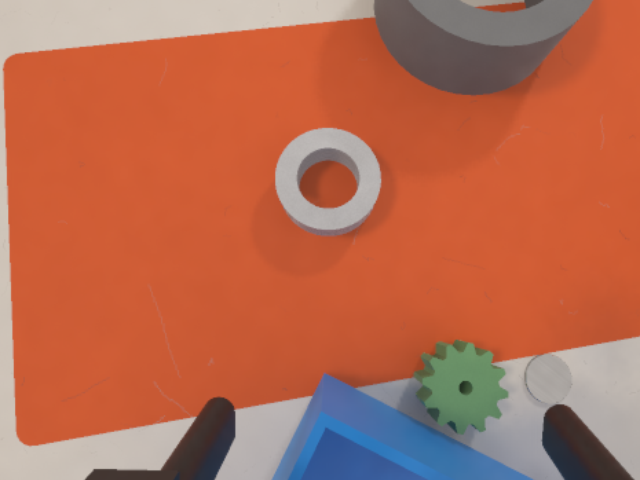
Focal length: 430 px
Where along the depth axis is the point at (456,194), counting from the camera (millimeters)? 235 mm
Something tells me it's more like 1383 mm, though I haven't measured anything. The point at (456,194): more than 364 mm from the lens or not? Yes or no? no
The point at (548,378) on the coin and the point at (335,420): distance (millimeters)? 140 mm
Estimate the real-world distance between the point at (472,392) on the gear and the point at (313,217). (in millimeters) 113 mm
